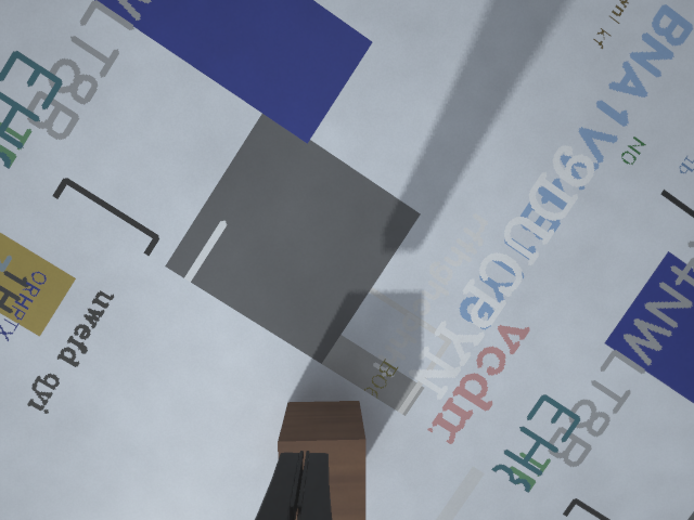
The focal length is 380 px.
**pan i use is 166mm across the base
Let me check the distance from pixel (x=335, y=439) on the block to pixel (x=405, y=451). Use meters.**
0.051

